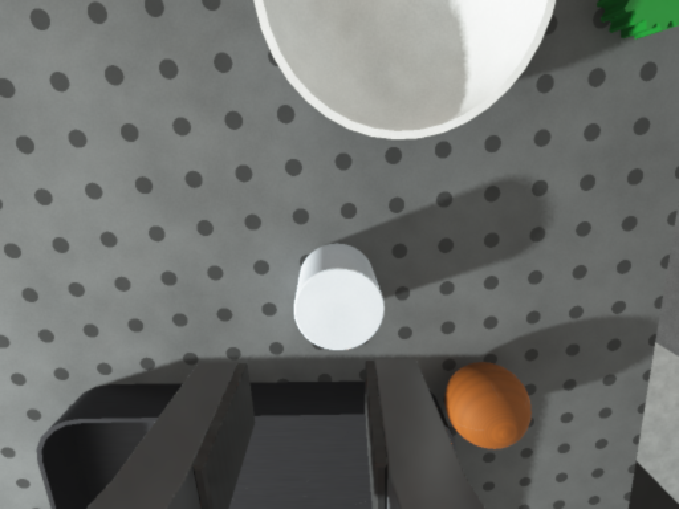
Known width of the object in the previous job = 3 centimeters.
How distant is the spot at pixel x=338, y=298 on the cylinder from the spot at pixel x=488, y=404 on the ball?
9 centimeters

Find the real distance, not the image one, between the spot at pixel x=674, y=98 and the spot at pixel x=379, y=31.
14 centimeters

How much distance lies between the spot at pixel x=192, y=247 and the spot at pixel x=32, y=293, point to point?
9 centimeters

